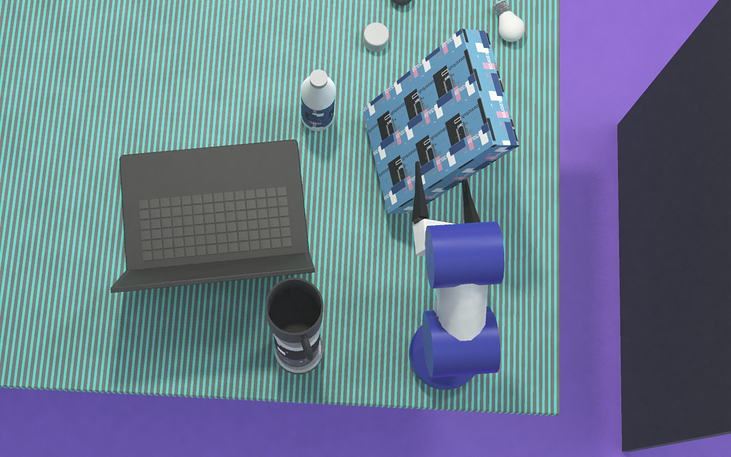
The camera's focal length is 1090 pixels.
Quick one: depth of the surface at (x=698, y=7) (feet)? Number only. 9.6
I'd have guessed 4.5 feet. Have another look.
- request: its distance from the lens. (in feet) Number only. 9.6
